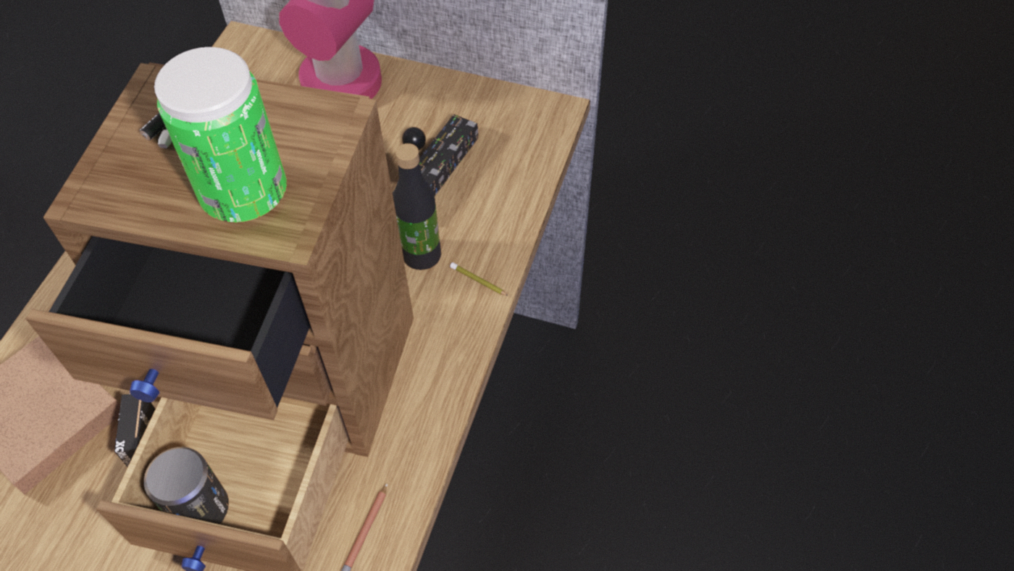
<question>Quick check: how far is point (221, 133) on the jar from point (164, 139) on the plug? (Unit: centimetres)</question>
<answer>Approx. 19.1 cm.</answer>
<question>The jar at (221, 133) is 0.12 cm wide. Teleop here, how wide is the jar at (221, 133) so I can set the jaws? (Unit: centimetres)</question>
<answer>About 8.5 cm, going by the photo. Is 0.12 cm a typo?</answer>
